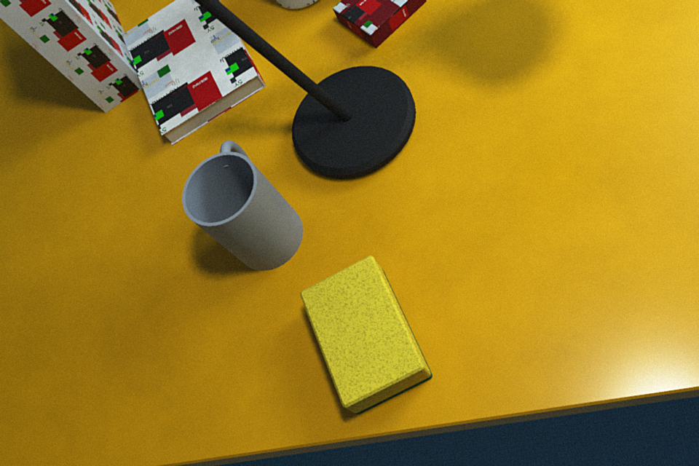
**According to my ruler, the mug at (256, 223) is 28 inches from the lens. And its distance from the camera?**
In camera coordinates, the mug at (256, 223) has a depth of 28 inches.

